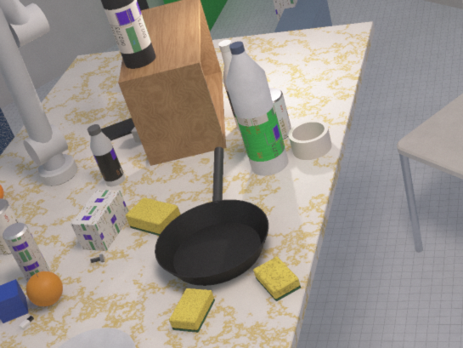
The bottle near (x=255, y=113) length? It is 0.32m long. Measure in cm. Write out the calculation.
Actual size ≈ 32.0 cm (given)
So the length is 32.0 cm.
